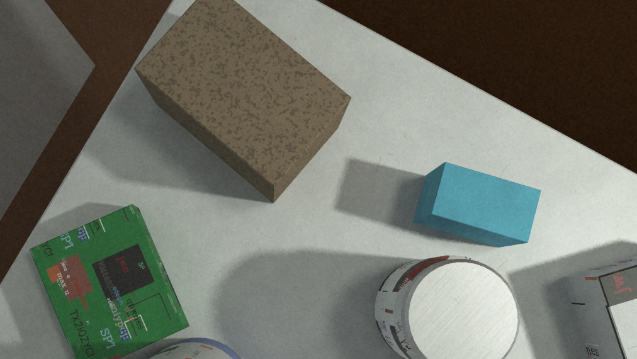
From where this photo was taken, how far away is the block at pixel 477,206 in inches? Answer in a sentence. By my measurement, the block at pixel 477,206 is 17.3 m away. About 17.3 inches, going by the photo. Is 17.3 m a typo?
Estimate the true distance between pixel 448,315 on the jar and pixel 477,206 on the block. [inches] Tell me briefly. Somewhere around 3.4 inches.
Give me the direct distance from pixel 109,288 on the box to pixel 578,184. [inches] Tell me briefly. ~13.4 inches
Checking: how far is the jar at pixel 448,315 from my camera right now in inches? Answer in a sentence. I'd say 15.1 inches.
